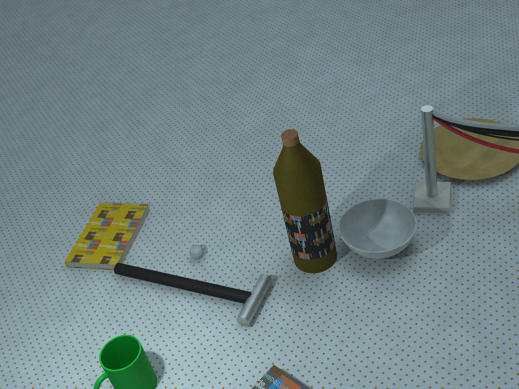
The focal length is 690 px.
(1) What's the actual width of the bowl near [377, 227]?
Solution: Approx. 0.15 m
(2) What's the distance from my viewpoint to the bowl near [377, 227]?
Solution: Approx. 1.42 m
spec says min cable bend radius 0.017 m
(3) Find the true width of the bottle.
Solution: Approx. 0.09 m
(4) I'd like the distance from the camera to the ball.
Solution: Approx. 1.45 m
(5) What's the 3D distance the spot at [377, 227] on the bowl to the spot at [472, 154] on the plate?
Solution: Approx. 0.3 m
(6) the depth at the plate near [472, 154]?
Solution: Approx. 1.54 m
